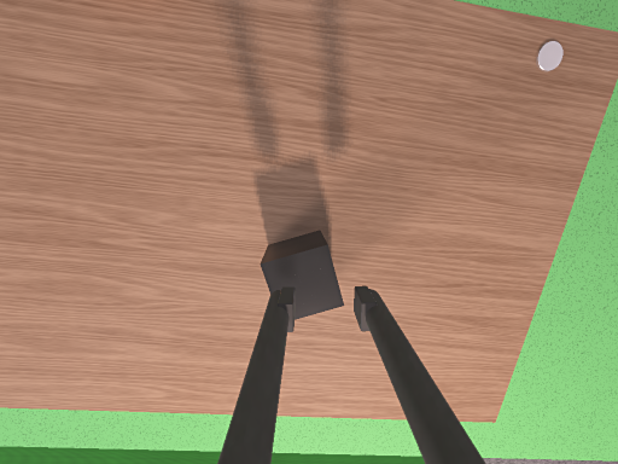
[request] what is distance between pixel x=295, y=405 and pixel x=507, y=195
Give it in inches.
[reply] 11.3 inches.
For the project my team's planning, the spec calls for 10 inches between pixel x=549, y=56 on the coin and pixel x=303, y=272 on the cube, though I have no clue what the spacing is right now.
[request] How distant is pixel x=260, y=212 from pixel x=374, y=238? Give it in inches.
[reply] 4 inches.
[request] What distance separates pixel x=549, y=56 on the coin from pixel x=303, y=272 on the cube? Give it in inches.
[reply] 9.9 inches.
